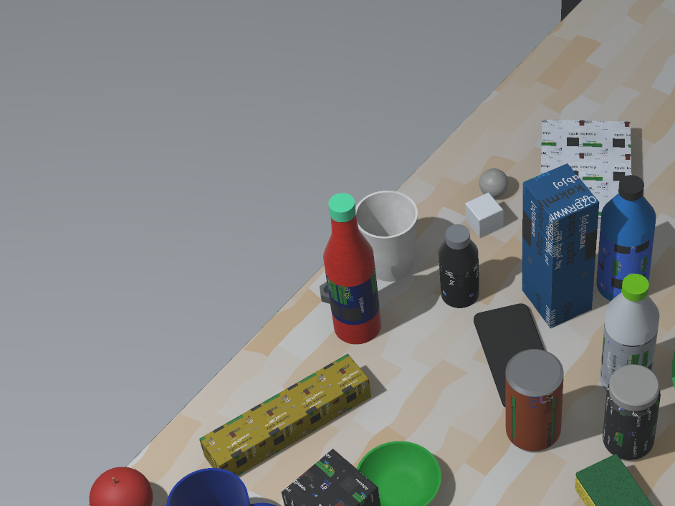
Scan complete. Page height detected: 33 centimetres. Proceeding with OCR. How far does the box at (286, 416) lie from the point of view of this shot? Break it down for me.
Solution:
Actual size ≈ 5.8 cm
Endpoints: (274, 396), (298, 439)
Size in the image = √((298 − 274)² + (439 − 396)²) = 49 px
Focal length ≈ 1470 px
Distance = focal length × actual size / size in the image = 1470 × 5.8 / 49 = 174.0 cm
